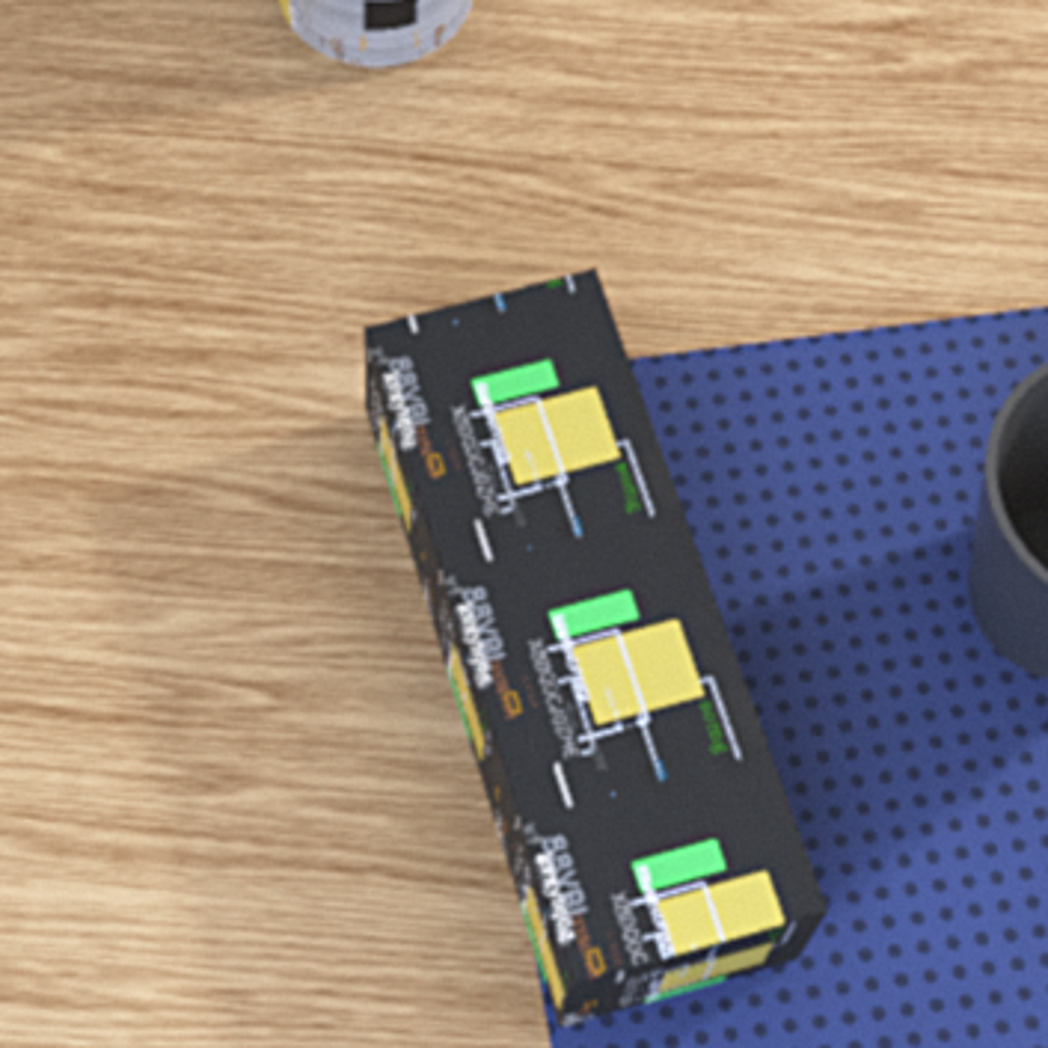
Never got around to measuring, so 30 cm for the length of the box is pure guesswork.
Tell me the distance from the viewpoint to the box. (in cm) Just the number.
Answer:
78.5
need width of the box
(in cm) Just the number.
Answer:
8.4
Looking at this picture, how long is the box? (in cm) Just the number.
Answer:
22
